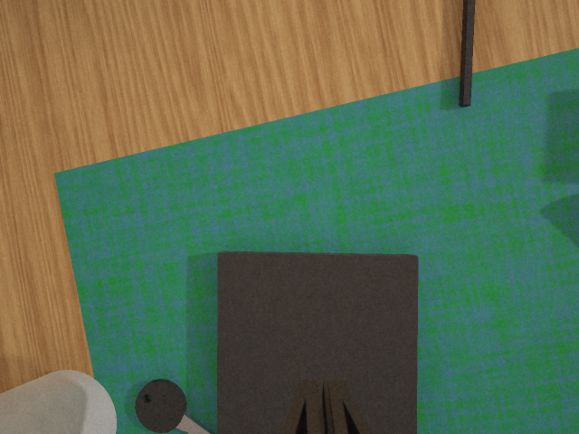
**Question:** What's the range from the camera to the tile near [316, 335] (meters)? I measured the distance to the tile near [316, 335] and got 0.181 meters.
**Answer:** 0.181 meters

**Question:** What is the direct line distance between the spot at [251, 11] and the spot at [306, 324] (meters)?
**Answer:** 0.161 meters

